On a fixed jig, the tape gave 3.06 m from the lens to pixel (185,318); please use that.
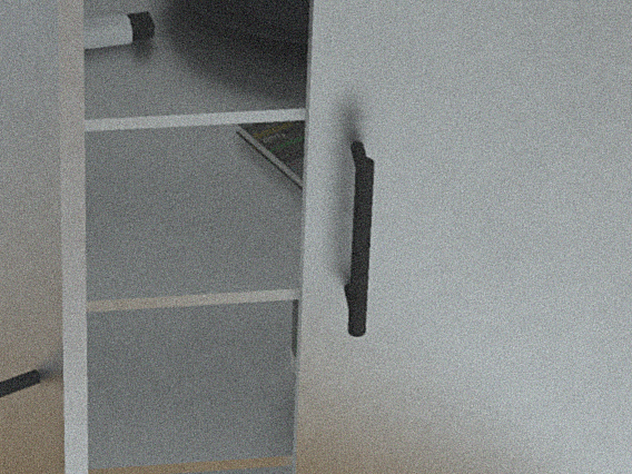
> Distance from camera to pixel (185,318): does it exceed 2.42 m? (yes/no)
yes
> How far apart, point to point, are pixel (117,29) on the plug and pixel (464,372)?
Straight line: 0.42 m.
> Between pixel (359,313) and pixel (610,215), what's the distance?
I get 0.22 m.
